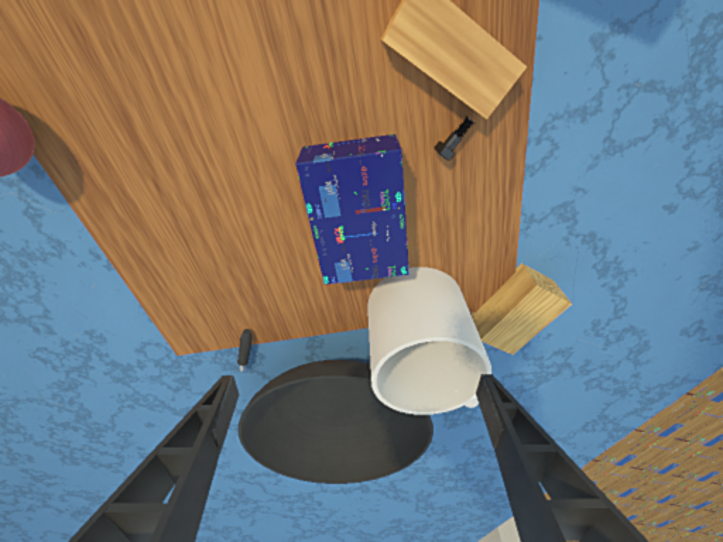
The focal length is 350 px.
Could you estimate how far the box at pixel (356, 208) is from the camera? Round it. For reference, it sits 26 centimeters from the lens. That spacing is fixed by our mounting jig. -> 26 centimeters.
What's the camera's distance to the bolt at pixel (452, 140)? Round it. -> 26 centimeters.
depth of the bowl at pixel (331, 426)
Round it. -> 48 centimeters.
